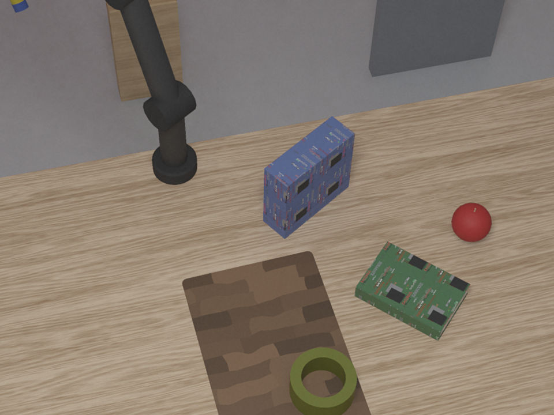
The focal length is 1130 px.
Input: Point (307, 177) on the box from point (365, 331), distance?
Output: Roughly 0.3 m
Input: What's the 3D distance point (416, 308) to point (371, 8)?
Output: Roughly 1.95 m
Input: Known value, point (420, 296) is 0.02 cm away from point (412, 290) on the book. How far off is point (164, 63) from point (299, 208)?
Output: Roughly 0.37 m
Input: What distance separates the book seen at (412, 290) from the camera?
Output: Roughly 2.04 m
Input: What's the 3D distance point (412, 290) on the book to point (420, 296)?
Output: I think there's been a mix-up: it looks like 0.02 m, not 0.02 cm.
